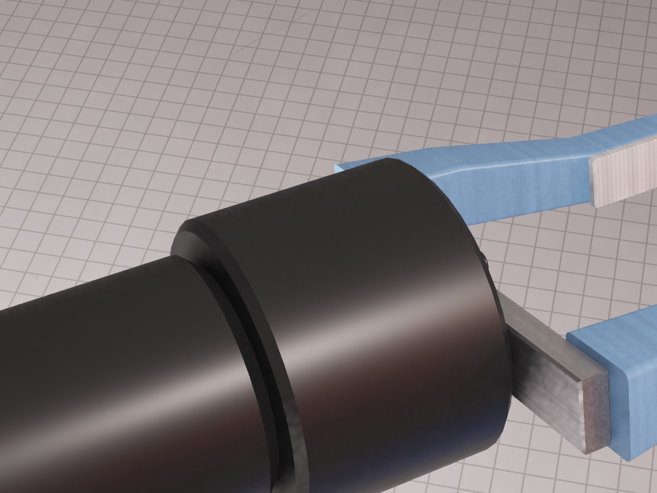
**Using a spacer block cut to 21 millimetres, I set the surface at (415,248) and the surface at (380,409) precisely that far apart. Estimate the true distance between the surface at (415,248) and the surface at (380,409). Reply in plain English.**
The Euclidean distance from the surface at (415,248) to the surface at (380,409) measures 21 millimetres.

